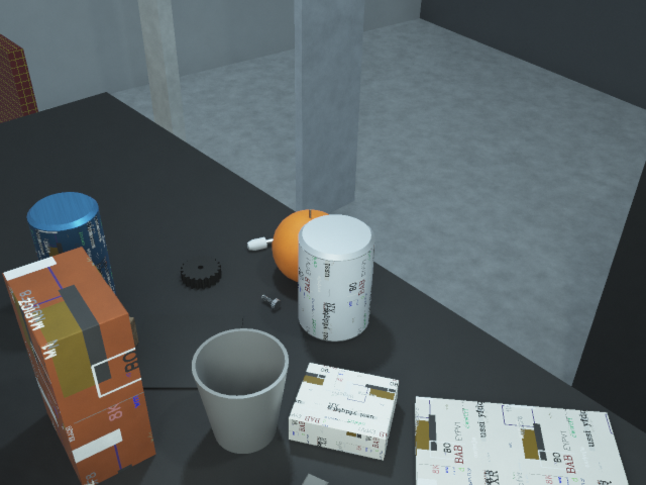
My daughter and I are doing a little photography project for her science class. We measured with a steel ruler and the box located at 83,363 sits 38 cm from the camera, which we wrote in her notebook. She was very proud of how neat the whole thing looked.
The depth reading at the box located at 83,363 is 38 cm.
